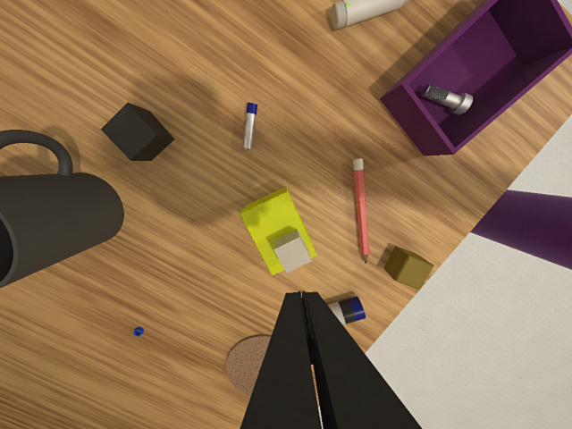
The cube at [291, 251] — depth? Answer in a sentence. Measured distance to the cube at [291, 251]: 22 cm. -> I'll go with the given 22 cm.
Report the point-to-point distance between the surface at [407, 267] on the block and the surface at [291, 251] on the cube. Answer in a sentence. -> It comes to 15.3 cm.
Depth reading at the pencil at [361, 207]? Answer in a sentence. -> The camera is 28.1 cm from the pencil at [361, 207].
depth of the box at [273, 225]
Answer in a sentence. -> It's 24.3 cm away.
